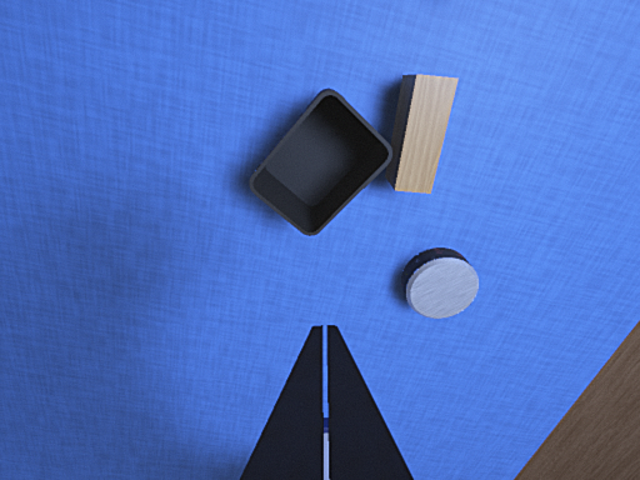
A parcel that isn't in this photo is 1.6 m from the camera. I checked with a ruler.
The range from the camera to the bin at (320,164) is 0.36 m.
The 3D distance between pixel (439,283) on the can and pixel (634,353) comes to 1.97 m.
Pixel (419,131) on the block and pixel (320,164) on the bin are 0.11 m apart.
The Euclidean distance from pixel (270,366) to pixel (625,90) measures 0.53 m.
